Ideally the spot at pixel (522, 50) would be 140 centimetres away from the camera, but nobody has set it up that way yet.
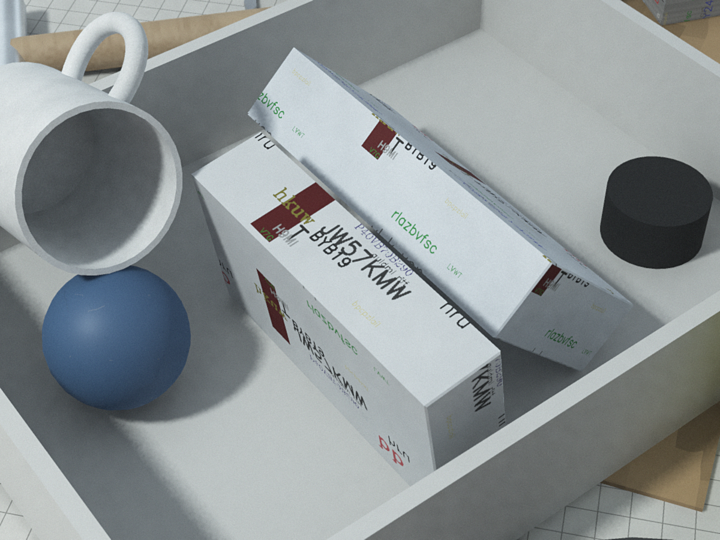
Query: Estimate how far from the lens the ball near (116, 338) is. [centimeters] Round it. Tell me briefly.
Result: Looks like 58 centimetres.
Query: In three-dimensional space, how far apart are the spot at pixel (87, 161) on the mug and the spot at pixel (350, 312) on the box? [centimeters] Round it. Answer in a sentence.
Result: It's about 20 centimetres.
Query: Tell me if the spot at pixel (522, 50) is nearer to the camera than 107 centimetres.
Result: Yes.
